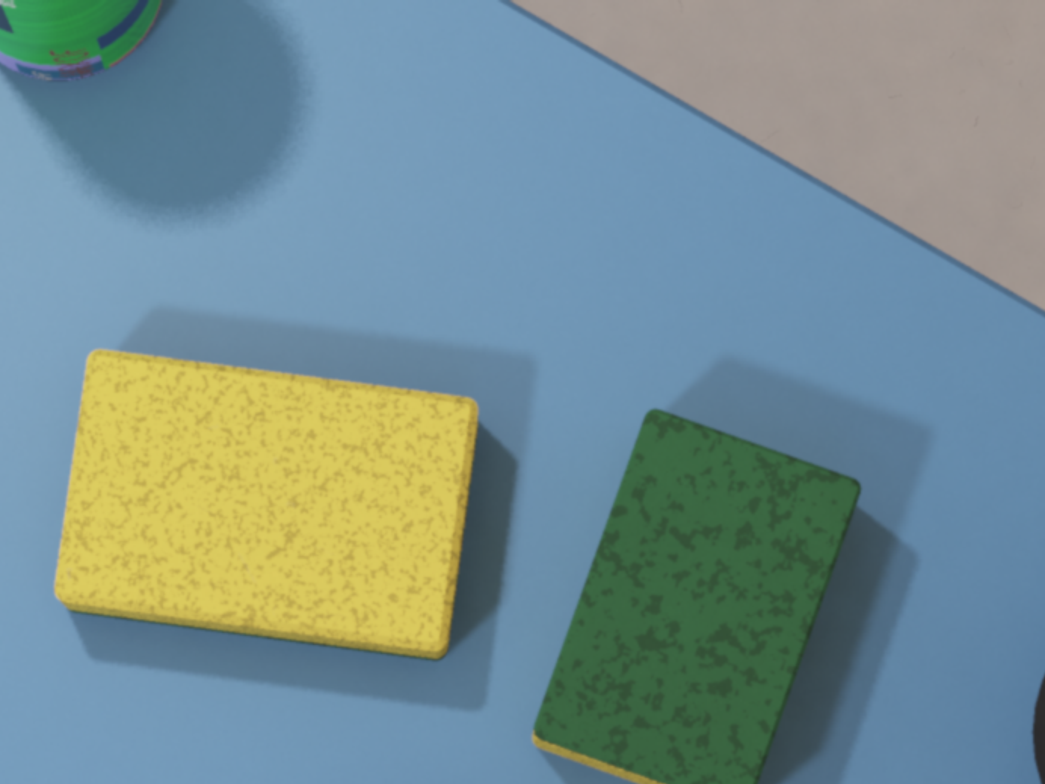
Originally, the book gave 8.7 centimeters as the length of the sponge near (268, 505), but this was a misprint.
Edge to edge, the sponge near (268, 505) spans 6.4 centimeters.
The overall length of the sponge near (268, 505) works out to 9.7 centimeters.
